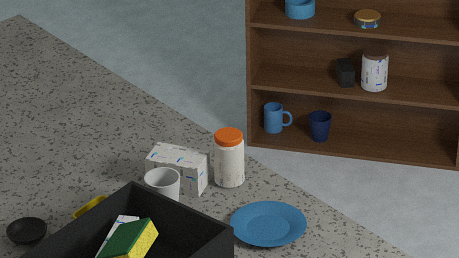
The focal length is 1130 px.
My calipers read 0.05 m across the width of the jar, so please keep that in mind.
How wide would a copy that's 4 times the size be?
0.2 m.
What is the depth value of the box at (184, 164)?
1.87 m.
